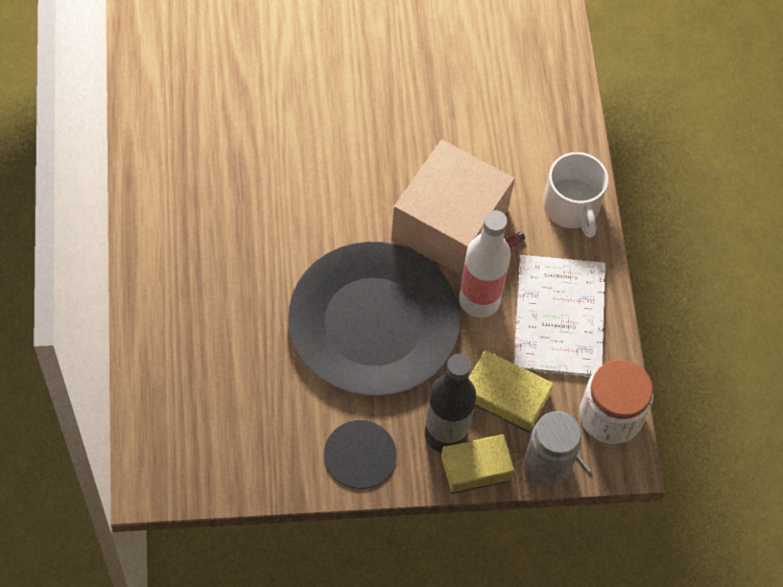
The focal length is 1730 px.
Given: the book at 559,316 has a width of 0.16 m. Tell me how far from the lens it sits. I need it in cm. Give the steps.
Actual size ≈ 16.0 cm (given)
Edges: (516, 313), (602, 318)
Size in the image = √((602 − 516)² + (318 − 313)²) = 86 px
Distance = focal length × actual size ÷ size in the image = 1730 × 16.0 ÷ 86 = 321.9 cm
